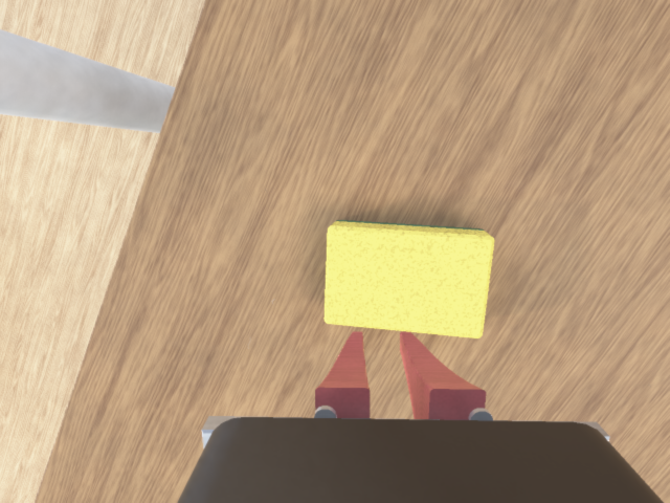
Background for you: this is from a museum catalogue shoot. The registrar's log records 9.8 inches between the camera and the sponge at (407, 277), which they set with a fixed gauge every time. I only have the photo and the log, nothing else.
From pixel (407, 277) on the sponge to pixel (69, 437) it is 12.9 inches.
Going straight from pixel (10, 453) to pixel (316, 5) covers 83.3 inches.
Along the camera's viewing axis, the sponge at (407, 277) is 9.8 inches out.
